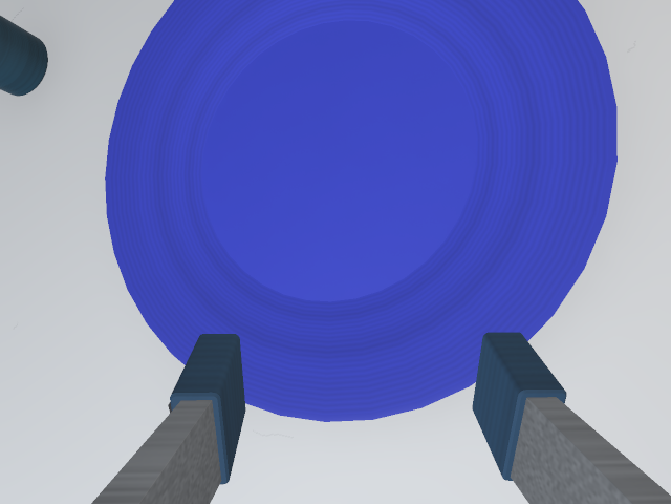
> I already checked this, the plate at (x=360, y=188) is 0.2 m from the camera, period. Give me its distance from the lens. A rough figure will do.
That's 0.2 m.
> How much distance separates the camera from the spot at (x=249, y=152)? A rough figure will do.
The camera is 0.22 m from the spot at (x=249, y=152).
